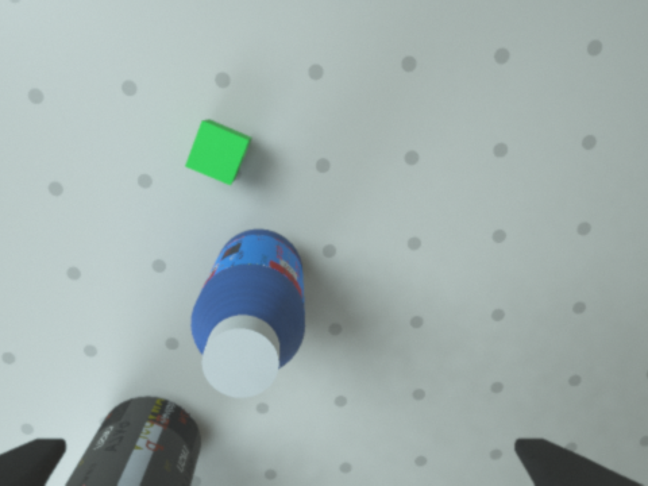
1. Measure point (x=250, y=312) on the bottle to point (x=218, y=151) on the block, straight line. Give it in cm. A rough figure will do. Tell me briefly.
The distance is about 10 cm.
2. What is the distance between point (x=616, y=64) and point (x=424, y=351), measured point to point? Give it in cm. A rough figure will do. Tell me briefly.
It's about 20 cm.
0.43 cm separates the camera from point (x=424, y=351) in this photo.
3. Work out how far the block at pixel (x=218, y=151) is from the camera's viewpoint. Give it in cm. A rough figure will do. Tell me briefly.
The camera is 27 cm from the block at pixel (x=218, y=151).
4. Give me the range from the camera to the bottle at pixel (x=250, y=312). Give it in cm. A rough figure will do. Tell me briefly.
About 21 cm.
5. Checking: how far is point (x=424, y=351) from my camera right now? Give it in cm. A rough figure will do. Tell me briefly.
It looks closer to 33 cm, so I'd double-check that 0.43 cm.
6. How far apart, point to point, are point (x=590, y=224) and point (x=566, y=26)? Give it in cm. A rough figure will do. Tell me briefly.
approx 12 cm
